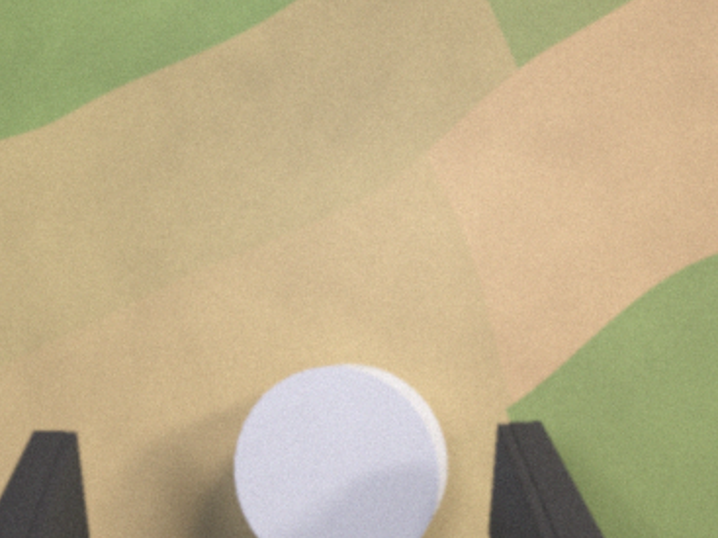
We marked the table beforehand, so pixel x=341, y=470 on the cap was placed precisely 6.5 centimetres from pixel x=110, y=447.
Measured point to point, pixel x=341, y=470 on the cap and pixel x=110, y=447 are 6.5 centimetres apart.
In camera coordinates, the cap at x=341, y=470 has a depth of 19.9 centimetres.
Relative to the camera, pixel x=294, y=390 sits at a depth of 20.2 centimetres.
